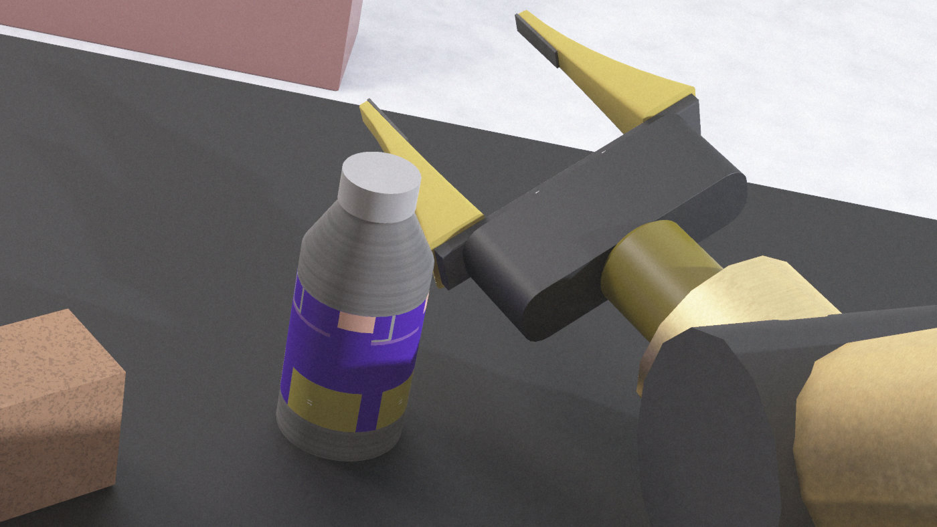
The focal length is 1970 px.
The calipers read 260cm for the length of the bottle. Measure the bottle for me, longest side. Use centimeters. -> 260cm can't be right. It looks like about 12.6cm.
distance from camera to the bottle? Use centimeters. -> 74.4cm.
